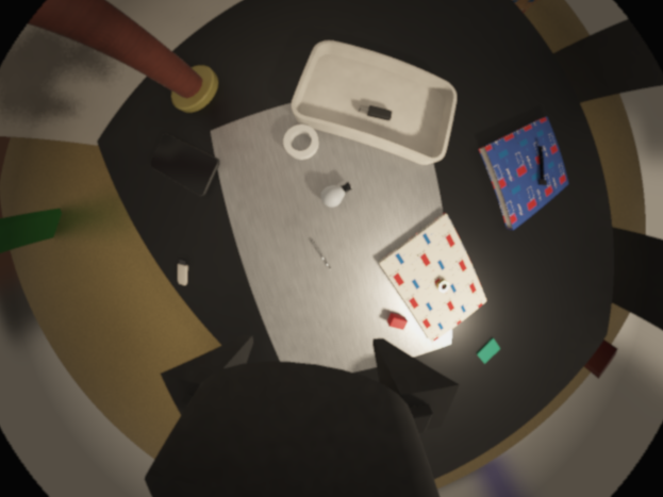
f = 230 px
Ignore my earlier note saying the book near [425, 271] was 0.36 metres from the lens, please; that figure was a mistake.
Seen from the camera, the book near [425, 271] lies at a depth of 0.367 metres.
